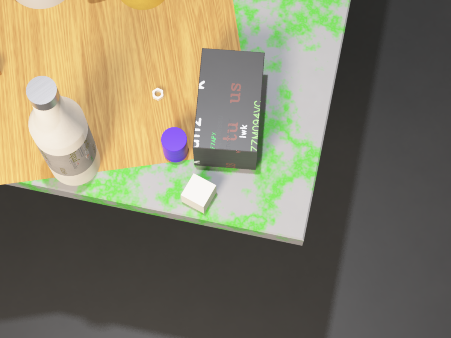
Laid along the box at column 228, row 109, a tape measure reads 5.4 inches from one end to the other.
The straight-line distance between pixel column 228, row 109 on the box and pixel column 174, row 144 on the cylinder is 3 inches.
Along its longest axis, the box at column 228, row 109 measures 5.4 inches.
